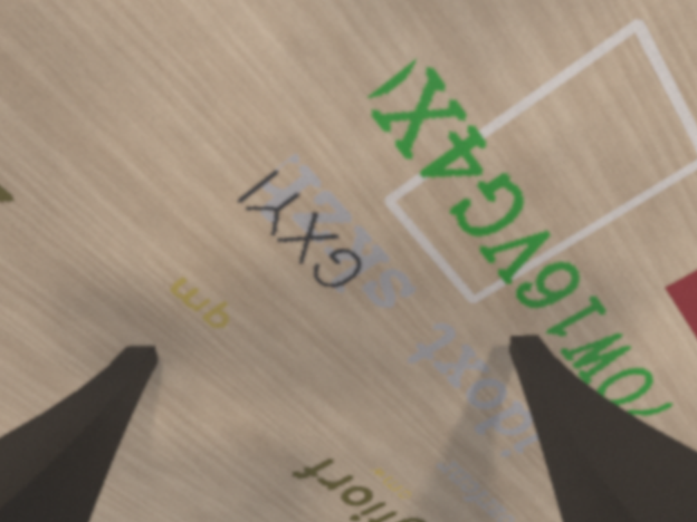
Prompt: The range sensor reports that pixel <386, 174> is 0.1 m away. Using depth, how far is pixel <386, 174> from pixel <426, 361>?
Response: 0.053 m

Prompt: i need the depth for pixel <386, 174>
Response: According to the information above, 0.1 m.

